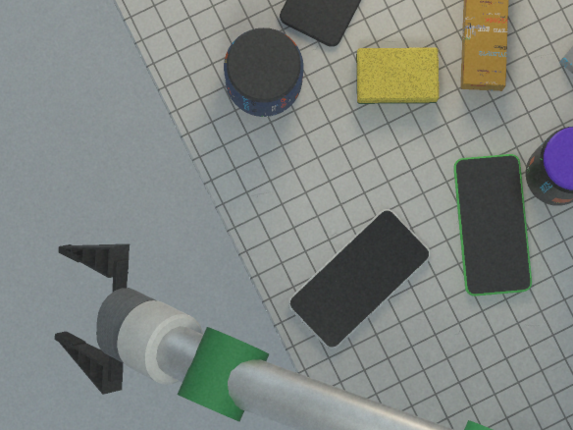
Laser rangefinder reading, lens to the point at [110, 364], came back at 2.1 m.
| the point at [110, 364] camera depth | 2.1 m |
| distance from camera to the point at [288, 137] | 2.34 m |
